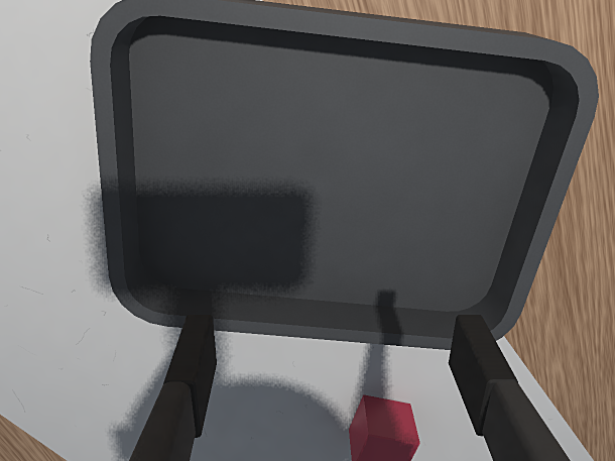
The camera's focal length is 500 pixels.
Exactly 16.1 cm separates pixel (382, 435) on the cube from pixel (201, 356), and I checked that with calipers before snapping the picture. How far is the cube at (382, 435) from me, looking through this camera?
25 cm
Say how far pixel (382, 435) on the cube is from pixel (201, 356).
16.1 cm
